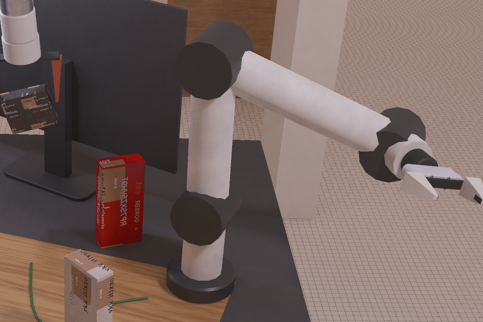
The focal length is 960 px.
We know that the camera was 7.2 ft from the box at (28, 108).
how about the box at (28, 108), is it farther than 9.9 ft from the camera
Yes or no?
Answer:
No.
